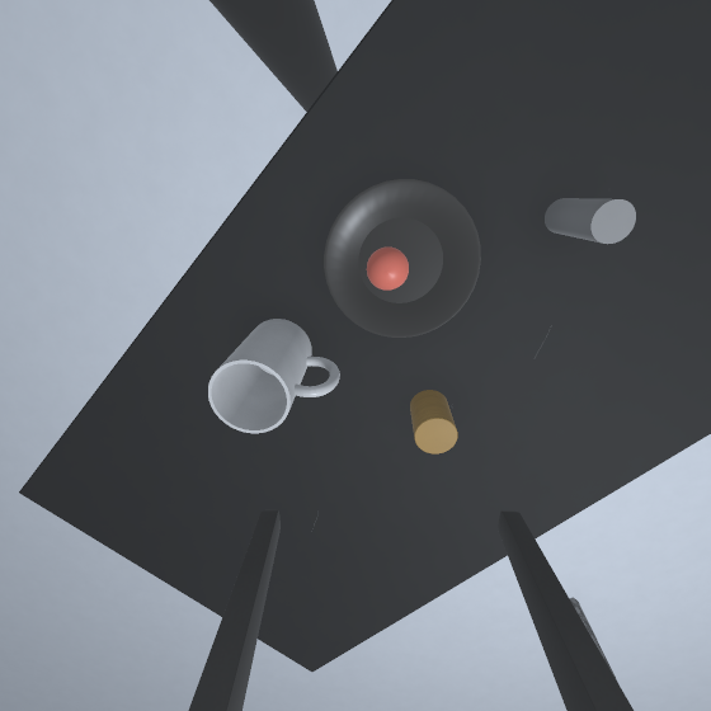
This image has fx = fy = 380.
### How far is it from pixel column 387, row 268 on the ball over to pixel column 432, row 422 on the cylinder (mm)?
156 mm.

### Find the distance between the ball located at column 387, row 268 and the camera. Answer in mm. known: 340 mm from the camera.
340 mm.

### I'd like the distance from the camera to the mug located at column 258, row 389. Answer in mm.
396 mm.

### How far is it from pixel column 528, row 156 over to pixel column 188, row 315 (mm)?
368 mm.

